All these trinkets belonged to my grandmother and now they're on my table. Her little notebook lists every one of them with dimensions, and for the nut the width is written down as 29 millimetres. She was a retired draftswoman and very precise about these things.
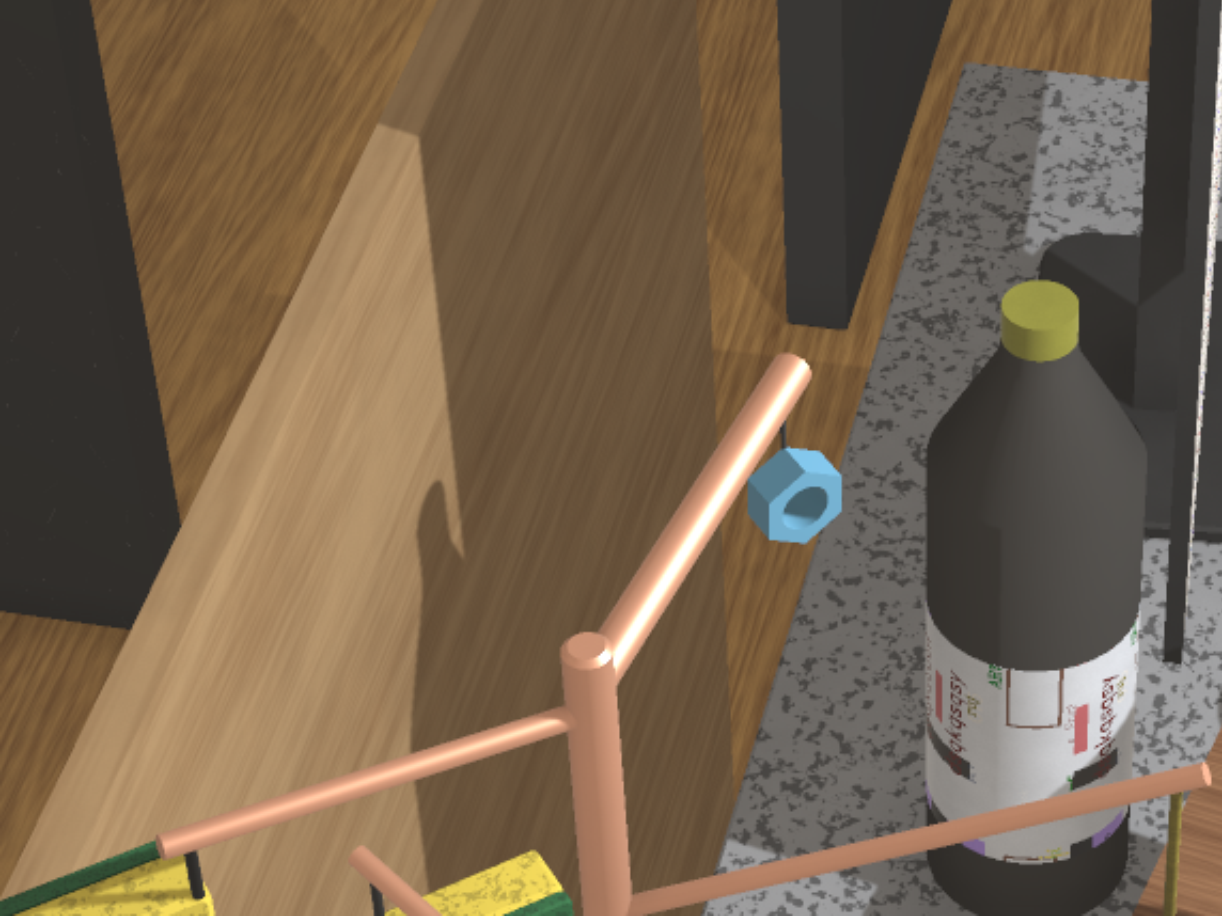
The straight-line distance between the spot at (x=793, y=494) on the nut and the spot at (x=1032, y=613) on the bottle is 382 millimetres.
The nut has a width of 29 millimetres.
